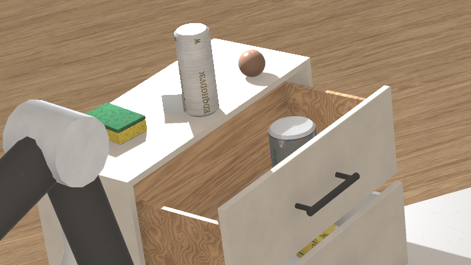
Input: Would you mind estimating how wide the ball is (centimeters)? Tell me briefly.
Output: Close to 4 cm.
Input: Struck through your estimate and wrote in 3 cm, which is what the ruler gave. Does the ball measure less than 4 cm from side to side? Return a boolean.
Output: true
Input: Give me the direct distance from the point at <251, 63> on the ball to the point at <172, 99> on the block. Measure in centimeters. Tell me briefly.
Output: Straight line: 11 cm.
